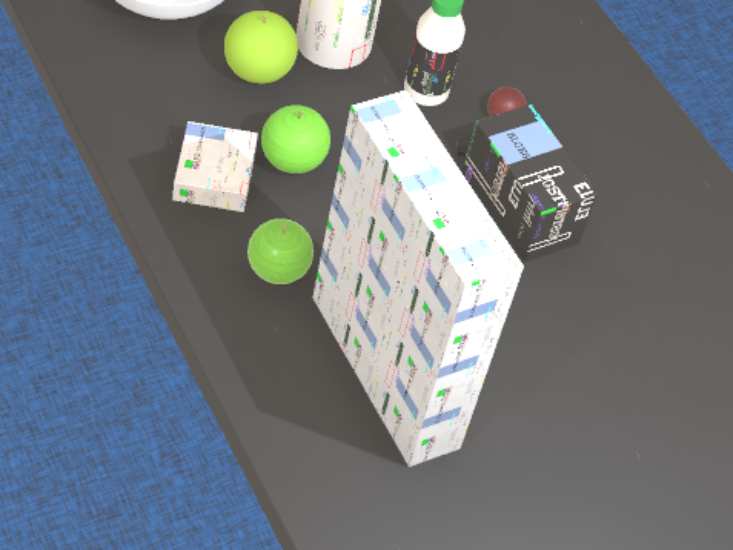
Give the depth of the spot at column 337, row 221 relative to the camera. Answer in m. 1.54 meters
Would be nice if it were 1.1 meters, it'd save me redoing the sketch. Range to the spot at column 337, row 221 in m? 1.54 meters
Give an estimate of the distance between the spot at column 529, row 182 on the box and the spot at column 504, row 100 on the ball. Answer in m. 0.15 meters
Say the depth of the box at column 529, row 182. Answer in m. 1.67 meters
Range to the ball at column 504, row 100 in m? 1.79 meters
